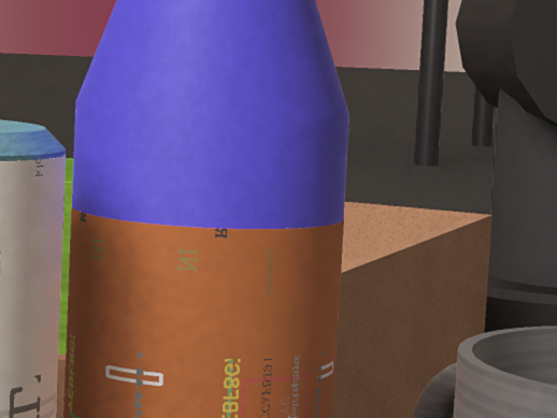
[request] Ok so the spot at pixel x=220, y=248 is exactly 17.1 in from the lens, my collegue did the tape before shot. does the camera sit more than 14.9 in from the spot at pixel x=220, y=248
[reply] yes
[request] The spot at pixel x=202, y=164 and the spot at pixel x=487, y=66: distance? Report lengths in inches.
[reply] 25 in
